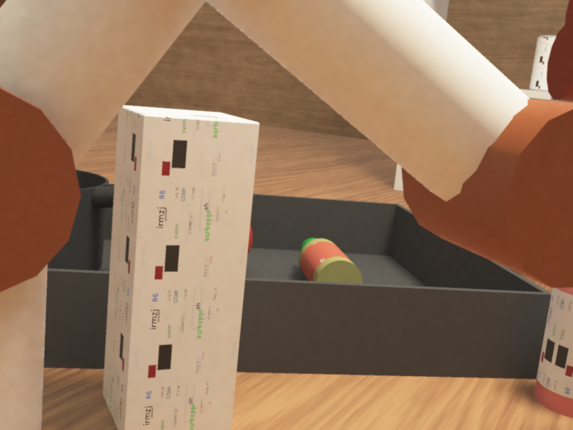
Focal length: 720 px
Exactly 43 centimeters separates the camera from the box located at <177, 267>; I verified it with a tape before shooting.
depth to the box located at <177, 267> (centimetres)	43
